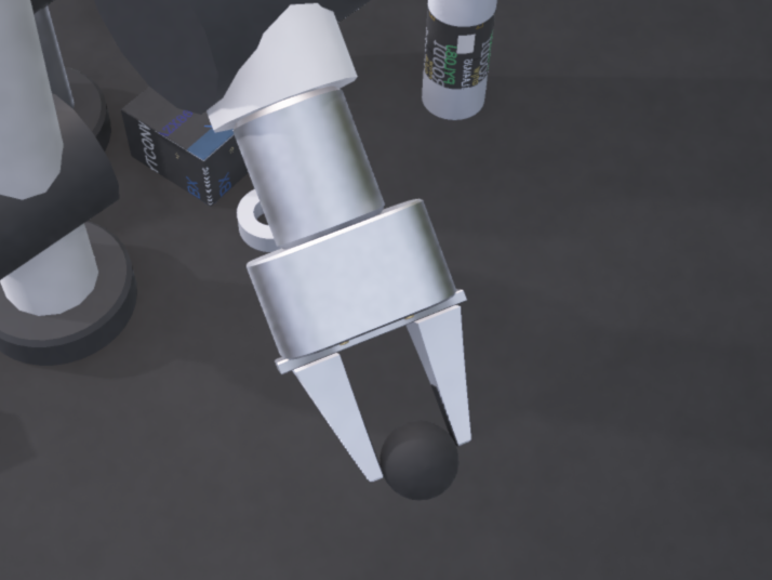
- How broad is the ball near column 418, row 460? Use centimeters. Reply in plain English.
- Around 3.9 cm across.
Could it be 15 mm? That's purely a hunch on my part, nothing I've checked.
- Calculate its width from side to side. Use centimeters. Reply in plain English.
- Close to 3.9 cm.
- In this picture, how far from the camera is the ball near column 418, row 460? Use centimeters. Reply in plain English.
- It's roughly 55.9 cm from the lens.
